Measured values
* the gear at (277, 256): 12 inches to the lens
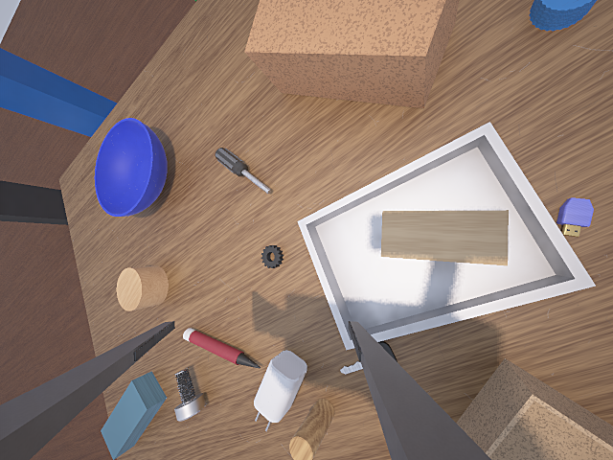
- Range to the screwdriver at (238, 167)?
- That's 12.8 inches.
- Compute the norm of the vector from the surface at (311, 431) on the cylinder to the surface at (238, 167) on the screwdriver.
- Straight line: 12.2 inches.
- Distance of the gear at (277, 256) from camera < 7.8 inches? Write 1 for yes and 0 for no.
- 0
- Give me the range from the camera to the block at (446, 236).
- 7.3 inches from the camera.
